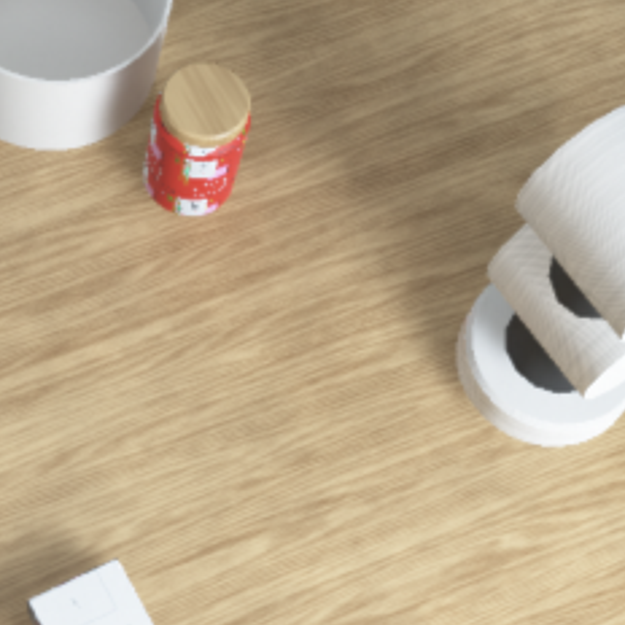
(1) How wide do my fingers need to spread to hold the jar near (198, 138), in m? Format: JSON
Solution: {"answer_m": 0.06}
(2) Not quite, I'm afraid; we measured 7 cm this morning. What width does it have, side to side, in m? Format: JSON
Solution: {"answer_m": 0.07}
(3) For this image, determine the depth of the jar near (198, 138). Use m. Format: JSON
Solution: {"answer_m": 1.46}
